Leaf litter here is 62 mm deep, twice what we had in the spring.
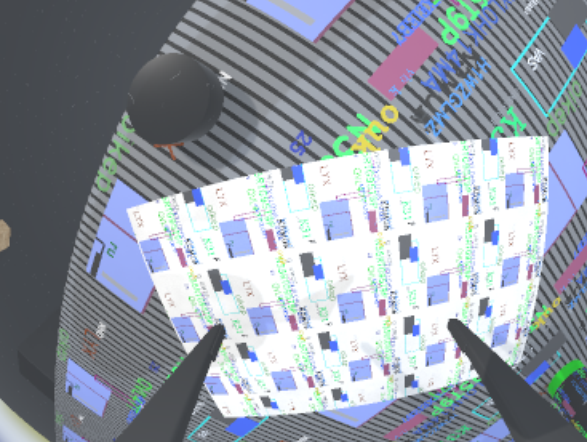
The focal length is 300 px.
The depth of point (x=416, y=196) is 169 mm.
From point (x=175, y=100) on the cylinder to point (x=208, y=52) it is 41 mm.
